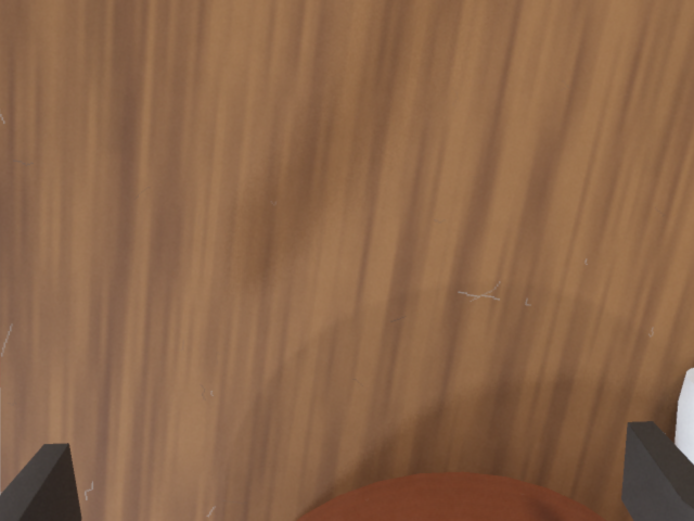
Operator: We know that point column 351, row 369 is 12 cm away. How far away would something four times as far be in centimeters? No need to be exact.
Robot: 48 cm
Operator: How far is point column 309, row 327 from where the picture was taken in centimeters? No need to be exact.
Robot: 12 cm
